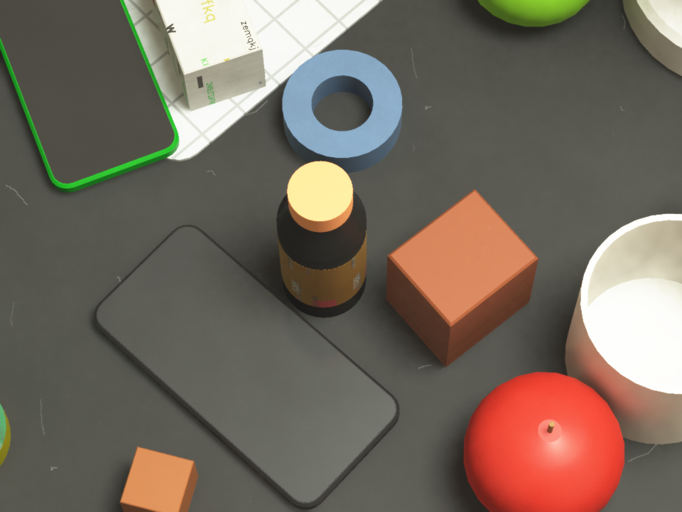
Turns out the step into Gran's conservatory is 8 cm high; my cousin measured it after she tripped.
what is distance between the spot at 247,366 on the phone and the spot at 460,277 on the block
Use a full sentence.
The Euclidean distance from the spot at 247,366 on the phone to the spot at 460,277 on the block measures 12 cm.
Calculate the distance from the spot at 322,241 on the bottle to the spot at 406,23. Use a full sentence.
The 3D distance between the spot at 322,241 on the bottle and the spot at 406,23 comes to 19 cm.
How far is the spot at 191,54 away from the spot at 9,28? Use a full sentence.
Measured point to point, the spot at 191,54 and the spot at 9,28 are 11 cm apart.
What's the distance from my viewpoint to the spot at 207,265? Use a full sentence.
The camera depth at the spot at 207,265 is 103 cm.
